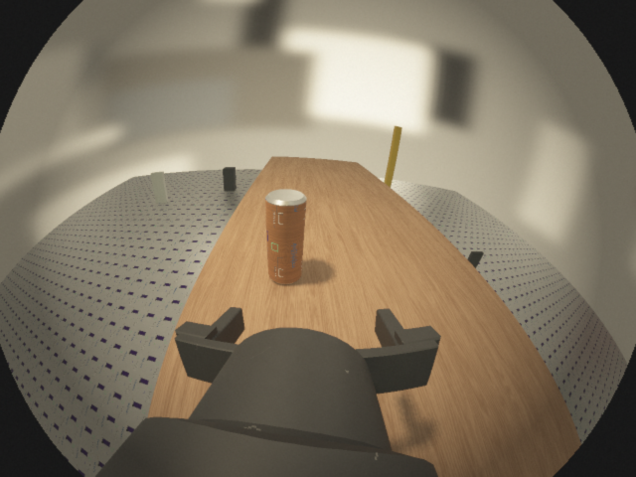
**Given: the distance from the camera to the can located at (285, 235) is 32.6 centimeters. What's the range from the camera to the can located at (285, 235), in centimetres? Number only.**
32.6

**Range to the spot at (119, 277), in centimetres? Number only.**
148.2

